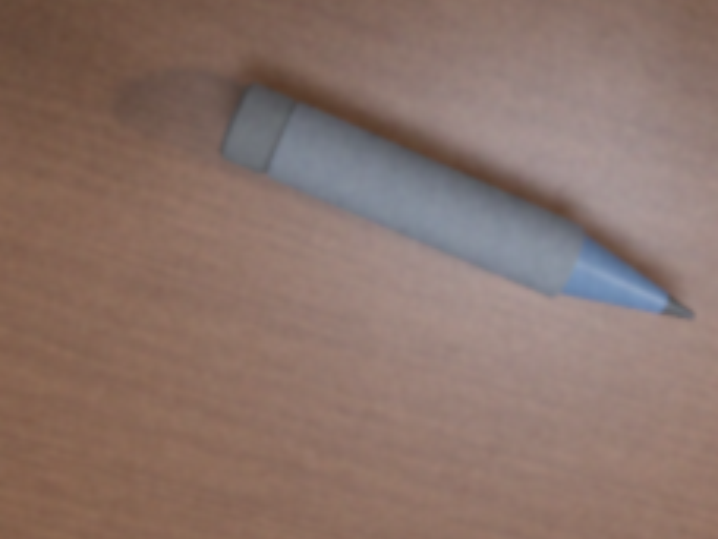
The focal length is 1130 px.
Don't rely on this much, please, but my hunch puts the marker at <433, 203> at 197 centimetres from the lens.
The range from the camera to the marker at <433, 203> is 20 centimetres.
